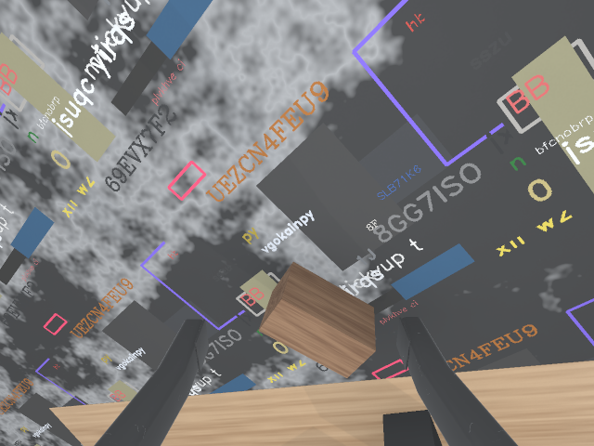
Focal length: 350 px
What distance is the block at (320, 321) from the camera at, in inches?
6.1
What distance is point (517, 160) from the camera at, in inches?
5.4
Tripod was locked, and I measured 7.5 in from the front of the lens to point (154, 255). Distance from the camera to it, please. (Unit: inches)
7.5
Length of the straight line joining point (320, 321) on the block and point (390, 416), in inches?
4.3
